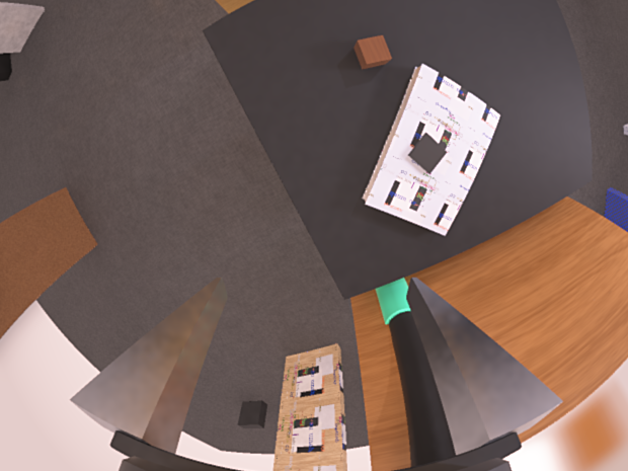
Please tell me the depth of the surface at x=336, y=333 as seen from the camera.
1580 mm.
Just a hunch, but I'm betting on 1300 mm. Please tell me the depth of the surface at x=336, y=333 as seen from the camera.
1580 mm.
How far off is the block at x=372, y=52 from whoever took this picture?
270 mm.
